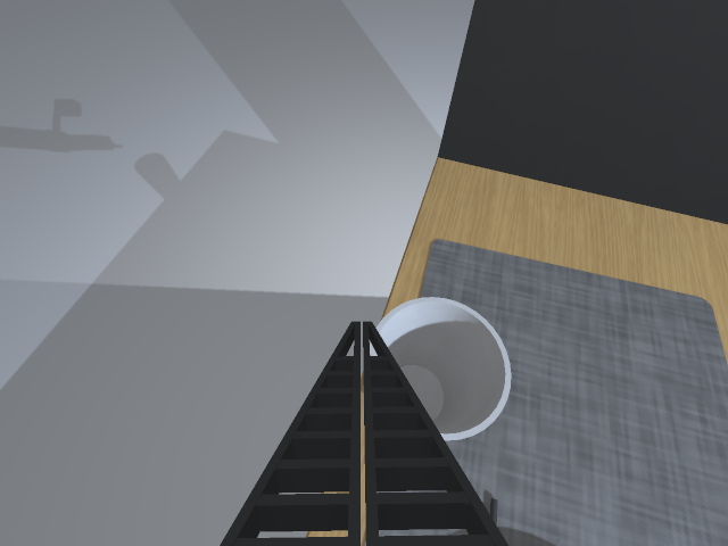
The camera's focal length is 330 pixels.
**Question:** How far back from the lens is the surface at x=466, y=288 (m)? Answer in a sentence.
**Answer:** The distance between the lens and the surface at x=466, y=288 is 0.319 metres.

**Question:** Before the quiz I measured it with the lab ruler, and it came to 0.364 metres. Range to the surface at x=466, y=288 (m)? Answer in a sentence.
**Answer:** The depth of the surface at x=466, y=288 is 0.364 metres.

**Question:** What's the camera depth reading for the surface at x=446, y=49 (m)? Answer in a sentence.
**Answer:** Measured from the camera, the surface at x=446, y=49 is 2.239 metres away.

